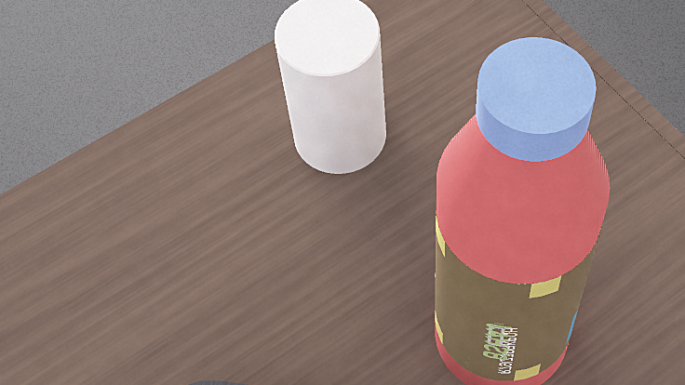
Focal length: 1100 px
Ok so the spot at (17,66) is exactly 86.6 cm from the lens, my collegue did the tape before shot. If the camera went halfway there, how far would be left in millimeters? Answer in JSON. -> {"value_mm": 433}
